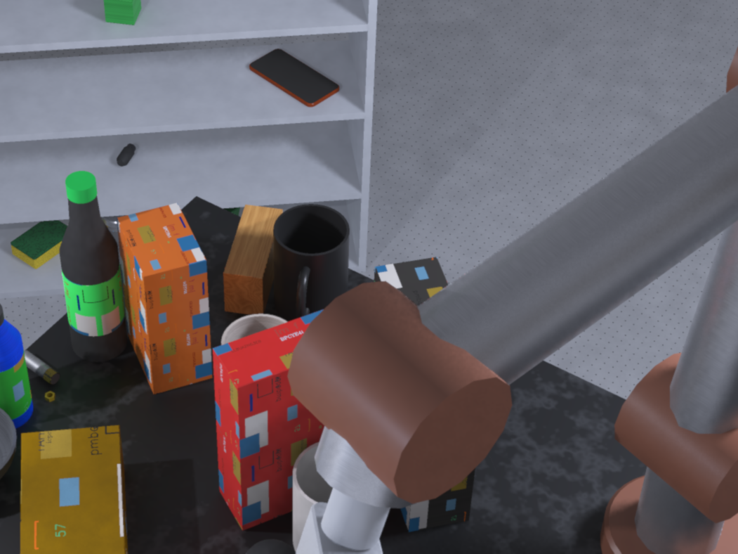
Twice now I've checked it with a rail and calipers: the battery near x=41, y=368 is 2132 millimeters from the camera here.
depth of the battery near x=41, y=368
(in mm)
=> 2132 millimeters
